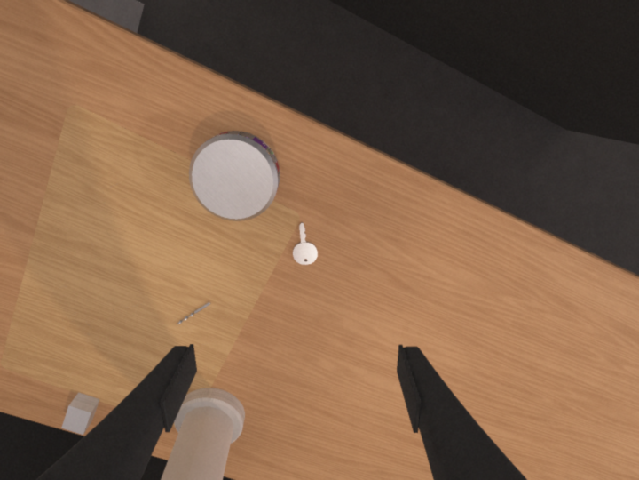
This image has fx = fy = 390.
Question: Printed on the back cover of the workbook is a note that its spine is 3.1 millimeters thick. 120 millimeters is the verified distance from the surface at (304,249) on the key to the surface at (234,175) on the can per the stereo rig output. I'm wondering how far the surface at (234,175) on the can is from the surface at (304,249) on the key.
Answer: 120 millimeters

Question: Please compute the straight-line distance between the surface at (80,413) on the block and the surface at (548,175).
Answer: 1525 millimeters

